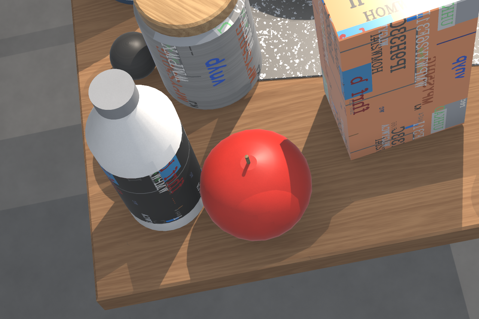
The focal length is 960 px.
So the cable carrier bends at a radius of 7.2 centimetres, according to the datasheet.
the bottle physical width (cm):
6.3
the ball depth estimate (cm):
77.3
